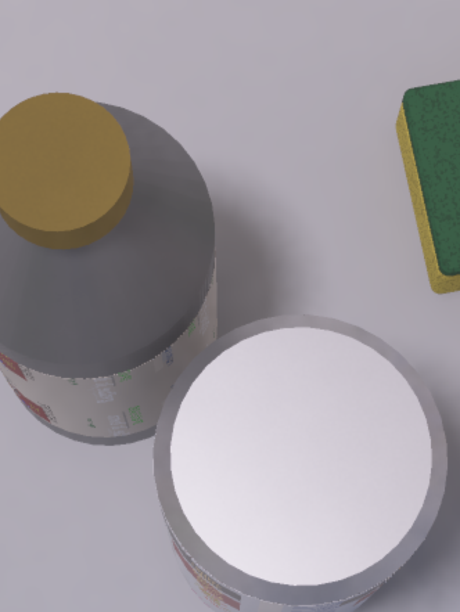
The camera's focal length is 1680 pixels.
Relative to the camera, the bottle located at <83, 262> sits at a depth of 36.5 centimetres.
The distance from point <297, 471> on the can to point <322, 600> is 2.9 centimetres.
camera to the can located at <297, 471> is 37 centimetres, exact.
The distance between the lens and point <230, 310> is 50.5 centimetres.
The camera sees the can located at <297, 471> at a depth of 37 centimetres.
